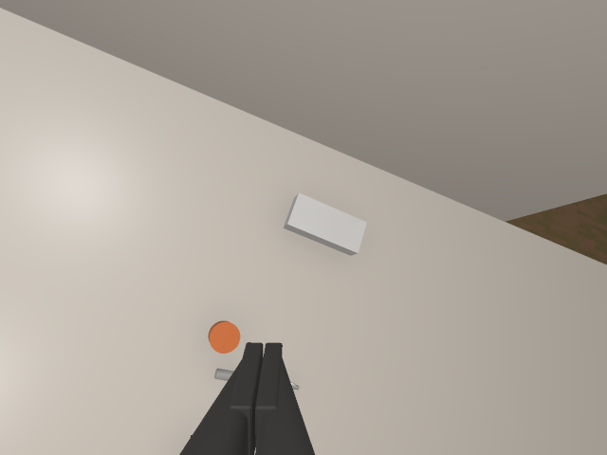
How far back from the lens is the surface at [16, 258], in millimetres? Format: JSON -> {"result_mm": 314}
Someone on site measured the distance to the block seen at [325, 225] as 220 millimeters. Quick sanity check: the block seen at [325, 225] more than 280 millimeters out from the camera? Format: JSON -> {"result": false}
